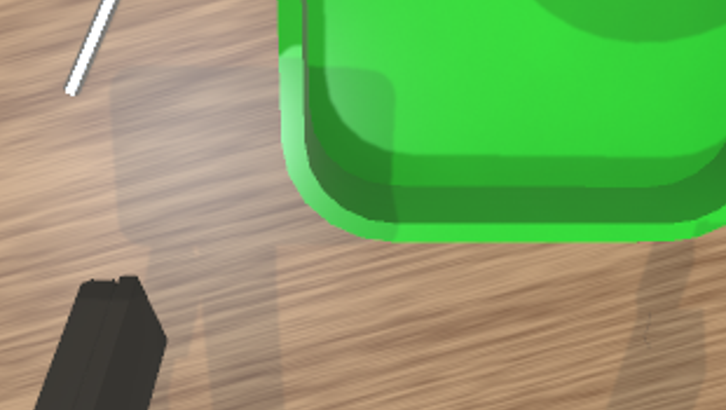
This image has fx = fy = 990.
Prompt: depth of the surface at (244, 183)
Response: About 21.1 cm from the camera.

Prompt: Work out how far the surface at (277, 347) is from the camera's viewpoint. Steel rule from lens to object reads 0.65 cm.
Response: It looks closer to 23.1 cm, so I'd double-check that 0.65 cm.

